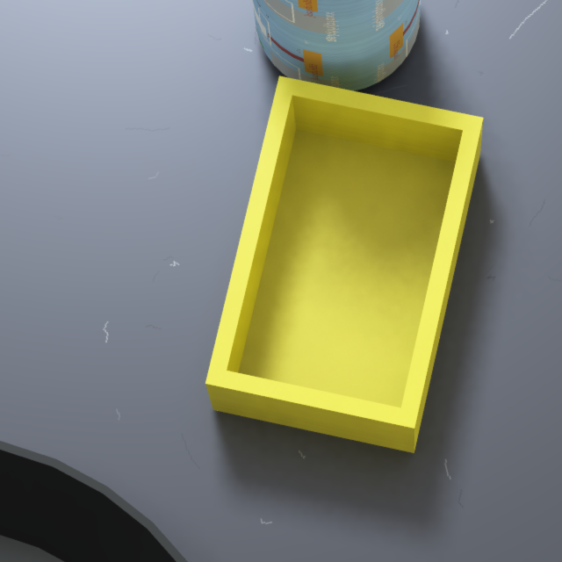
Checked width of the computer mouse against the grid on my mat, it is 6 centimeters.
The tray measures 8 centimeters across.
